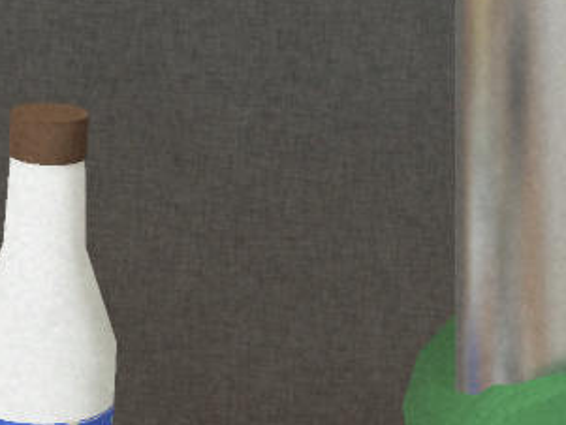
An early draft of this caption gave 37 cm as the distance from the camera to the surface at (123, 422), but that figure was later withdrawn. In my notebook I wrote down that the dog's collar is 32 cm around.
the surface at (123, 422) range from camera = 151 cm
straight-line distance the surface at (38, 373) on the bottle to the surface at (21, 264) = 4 cm
